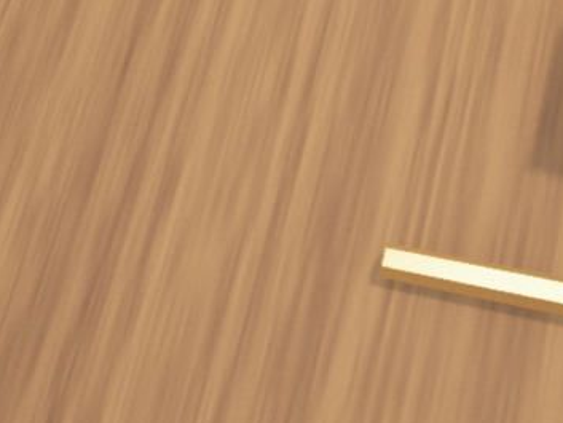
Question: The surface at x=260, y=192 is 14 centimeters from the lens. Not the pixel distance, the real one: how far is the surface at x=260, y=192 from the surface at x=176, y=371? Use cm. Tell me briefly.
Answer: Straight line: 3 centimeters.

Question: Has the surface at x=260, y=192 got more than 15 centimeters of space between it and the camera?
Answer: no

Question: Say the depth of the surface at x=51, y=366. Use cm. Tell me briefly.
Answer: Depth: 14 centimeters.

